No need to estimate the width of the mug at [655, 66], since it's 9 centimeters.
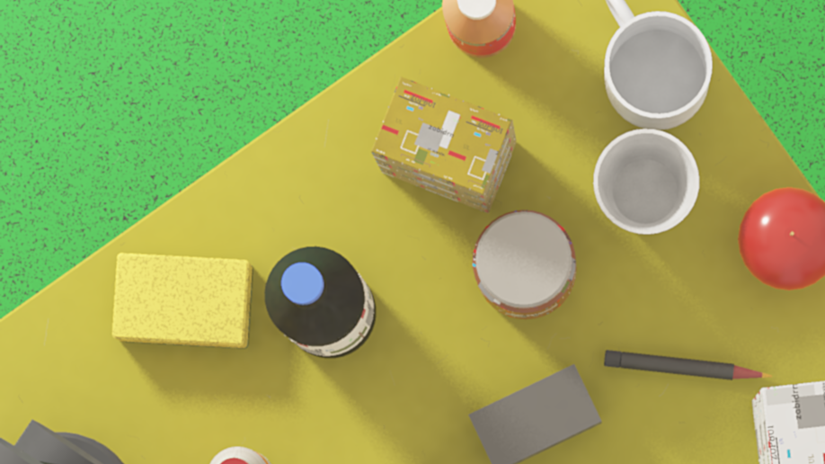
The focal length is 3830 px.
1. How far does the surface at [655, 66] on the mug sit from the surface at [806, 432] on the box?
39 centimeters
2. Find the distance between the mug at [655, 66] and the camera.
325 centimeters
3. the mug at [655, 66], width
9 centimeters
